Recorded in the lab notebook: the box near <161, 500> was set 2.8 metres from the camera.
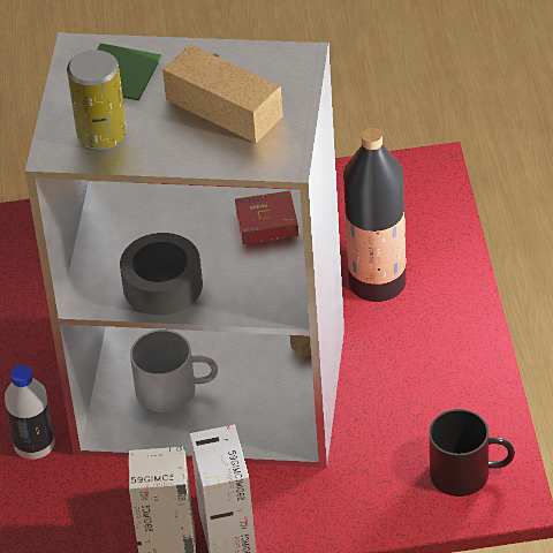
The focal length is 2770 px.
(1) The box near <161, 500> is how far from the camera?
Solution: 2.8 metres
